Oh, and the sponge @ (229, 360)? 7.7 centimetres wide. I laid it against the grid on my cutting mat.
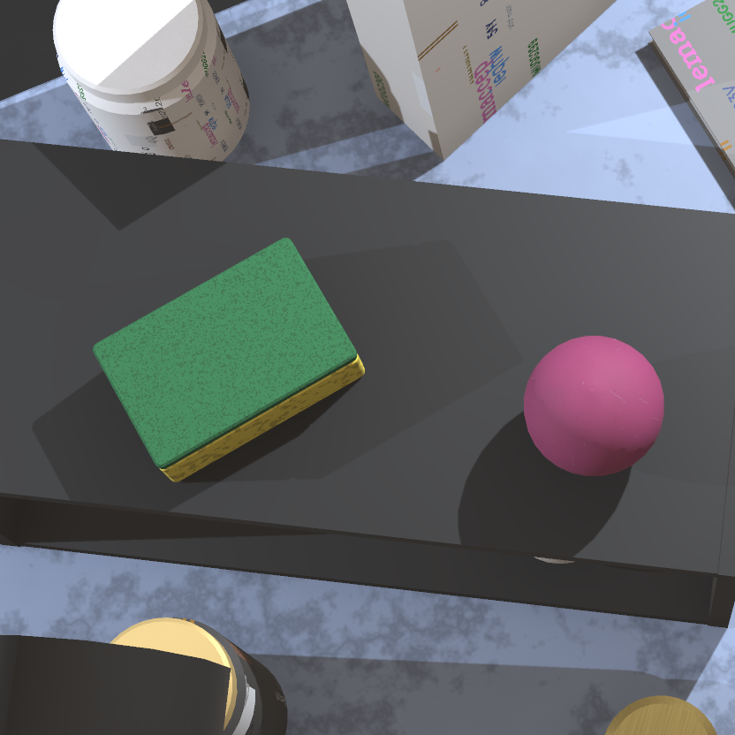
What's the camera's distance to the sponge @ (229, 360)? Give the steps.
True size = 7.7 cm (from the question)
Opposite edges: (189, 291), (268, 430)
Size in pixels = sqrt((268 - 189)^2 + (430 - 291)^2) = 160 px
Focal length: about 2110 px
Depth = focal length * true size / size in pixels = 2110 * 7.7 / 160 = 101.5 cm
